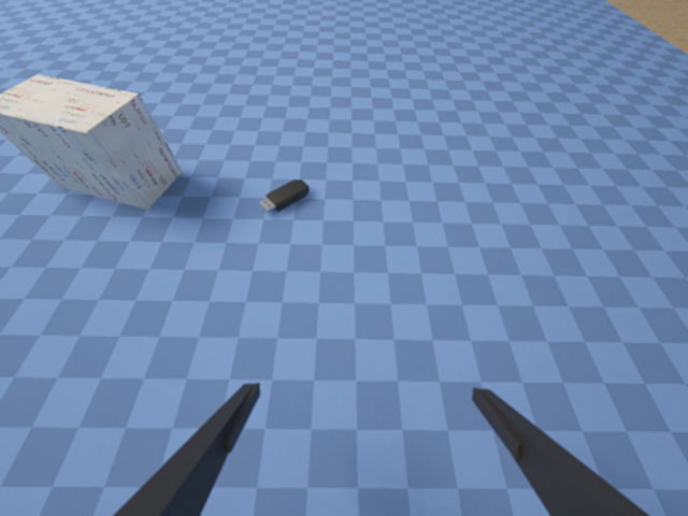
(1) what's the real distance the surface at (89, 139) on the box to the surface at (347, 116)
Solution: The segment joining the surface at (89, 139) on the box and the surface at (347, 116) has a length of 10.2 inches.
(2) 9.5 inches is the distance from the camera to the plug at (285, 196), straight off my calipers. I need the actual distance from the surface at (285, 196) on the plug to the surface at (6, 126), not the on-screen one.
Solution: The distance from the surface at (285, 196) on the plug to the surface at (6, 126) is 7.8 inches.
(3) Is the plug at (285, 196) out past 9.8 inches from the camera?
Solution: nope
